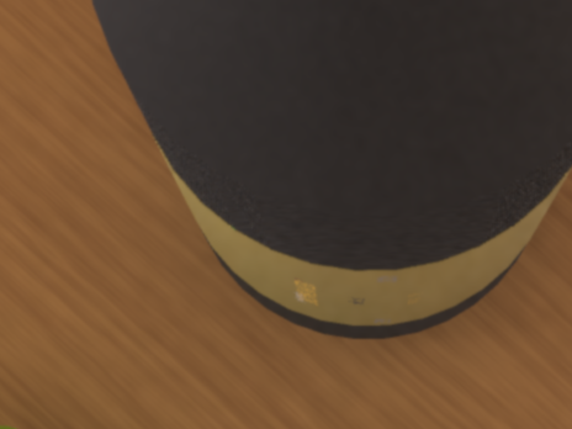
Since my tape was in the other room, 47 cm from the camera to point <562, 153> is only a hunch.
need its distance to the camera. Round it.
37 cm
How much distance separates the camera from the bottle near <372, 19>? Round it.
33 cm
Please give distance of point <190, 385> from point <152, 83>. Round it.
24 cm
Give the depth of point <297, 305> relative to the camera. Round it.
54 cm
